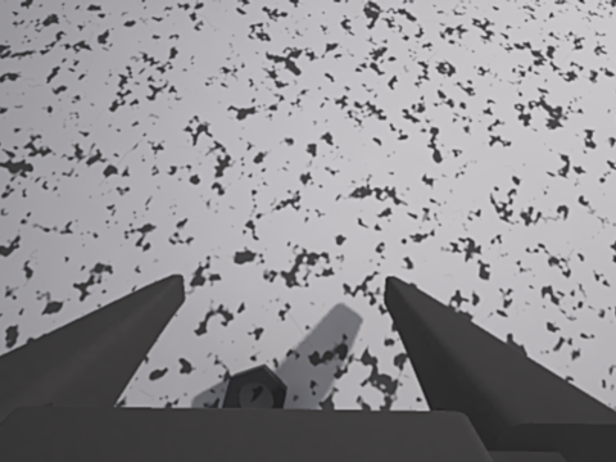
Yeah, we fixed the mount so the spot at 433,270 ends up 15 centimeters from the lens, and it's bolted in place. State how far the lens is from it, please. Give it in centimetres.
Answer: 15 centimeters
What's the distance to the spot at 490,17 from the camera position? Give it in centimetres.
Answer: 19.8 centimeters
